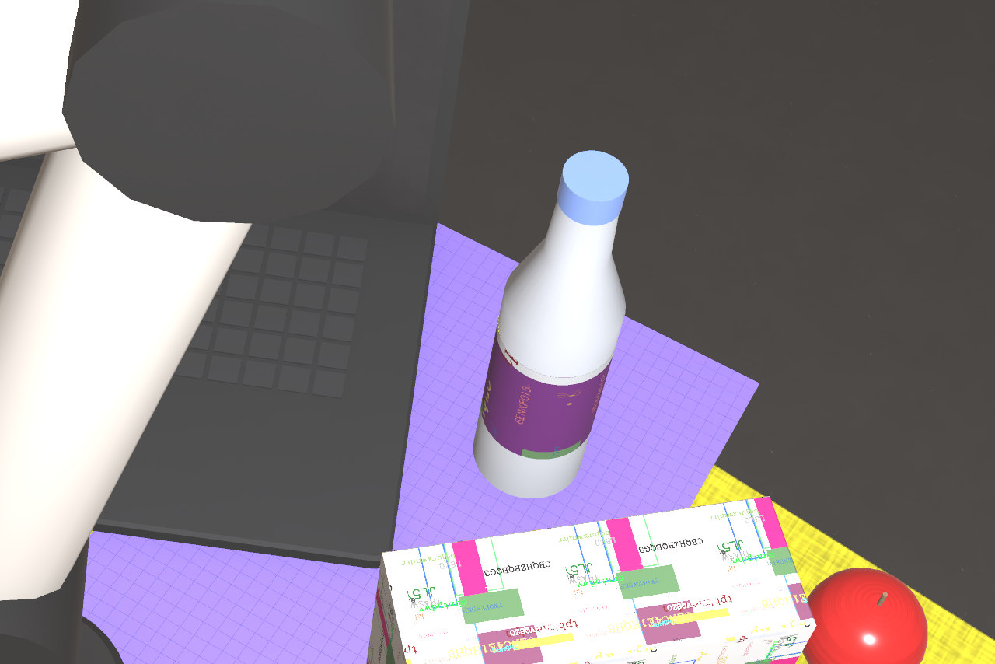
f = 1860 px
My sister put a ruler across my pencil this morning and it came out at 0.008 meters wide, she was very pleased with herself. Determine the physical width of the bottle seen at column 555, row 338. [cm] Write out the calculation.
Depth ≈ 89.8 cm
Endpoints: (500, 307), (616, 340)
Span in pixels = √((616 - 500)² + (340 - 307)²) = 121 px
Physical span = depth × span in pixels / focal length = 89.8 × 121 / 1860 = 5.8 cm
